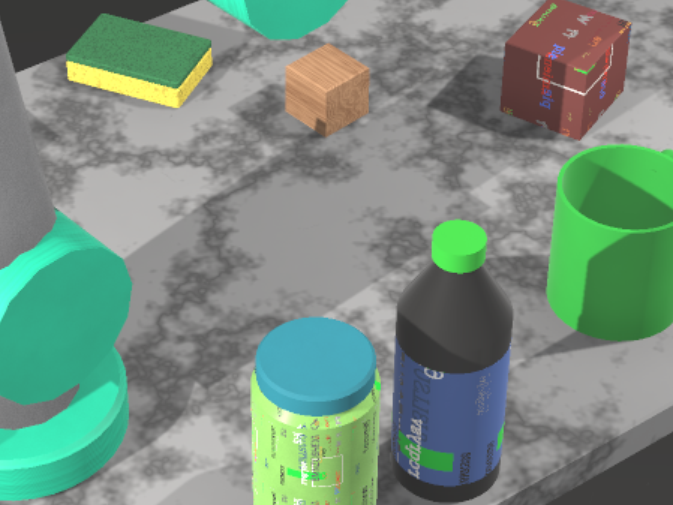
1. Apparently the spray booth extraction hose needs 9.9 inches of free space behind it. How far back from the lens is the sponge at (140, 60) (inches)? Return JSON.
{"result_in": 60.2}
